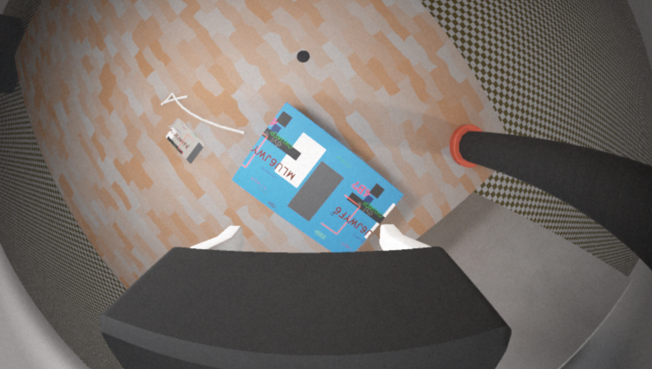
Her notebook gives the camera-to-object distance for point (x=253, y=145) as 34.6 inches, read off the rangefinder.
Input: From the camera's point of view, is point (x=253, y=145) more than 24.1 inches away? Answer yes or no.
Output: Yes
